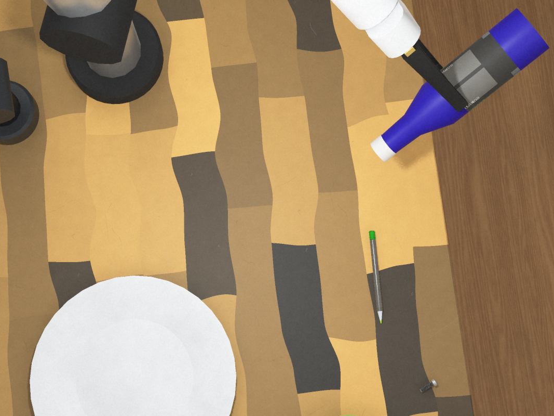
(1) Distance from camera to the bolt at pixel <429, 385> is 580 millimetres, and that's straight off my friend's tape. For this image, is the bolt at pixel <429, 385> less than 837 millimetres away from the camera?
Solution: Yep.
